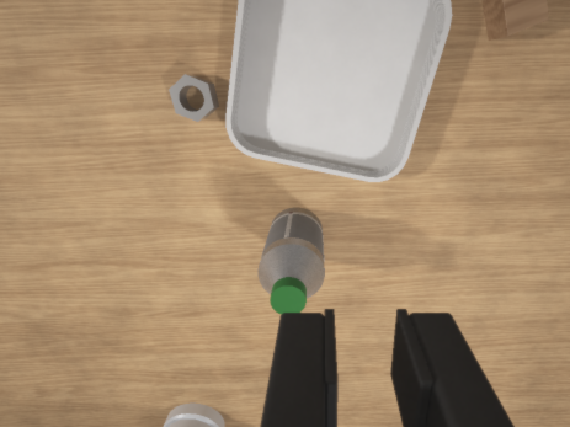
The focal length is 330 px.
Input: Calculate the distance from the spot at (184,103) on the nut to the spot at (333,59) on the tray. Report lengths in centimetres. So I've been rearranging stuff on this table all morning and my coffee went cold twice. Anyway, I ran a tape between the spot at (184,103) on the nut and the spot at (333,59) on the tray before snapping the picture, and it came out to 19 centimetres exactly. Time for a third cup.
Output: It comes to 19 centimetres.
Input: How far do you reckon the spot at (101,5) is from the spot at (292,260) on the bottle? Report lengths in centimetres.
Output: Straight line: 36.5 centimetres.
